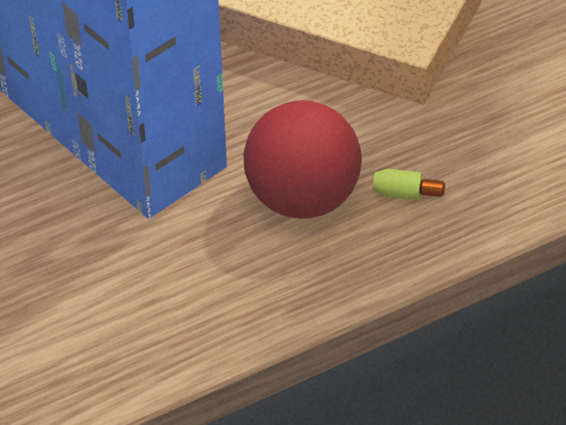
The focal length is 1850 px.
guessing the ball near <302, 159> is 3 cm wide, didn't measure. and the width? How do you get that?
Depth ≈ 100.6 cm
Edge pixels: (260, 117), (343, 200)
Span in the image = √((343 - 260)² + (200 - 117)²) = 117 px
Physical span = depth · span in the image / focal length = 100.6 · 117 / 1850 = 6.4 cm
